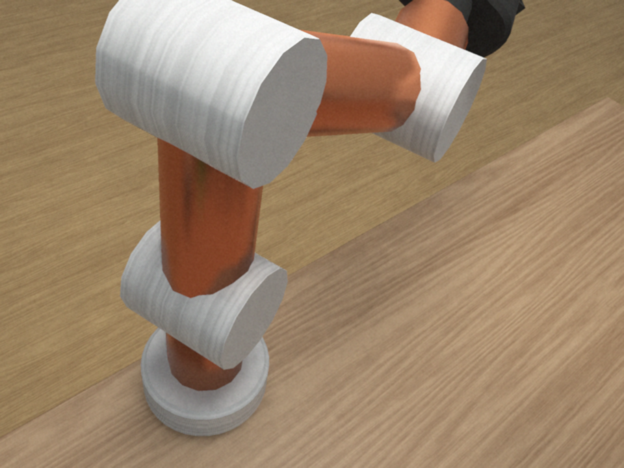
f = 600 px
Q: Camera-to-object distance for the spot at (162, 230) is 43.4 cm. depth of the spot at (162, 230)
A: 43.4 cm.
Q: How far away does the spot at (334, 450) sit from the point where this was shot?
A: That's 58.9 cm.
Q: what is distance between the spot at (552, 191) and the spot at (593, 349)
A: 28 cm
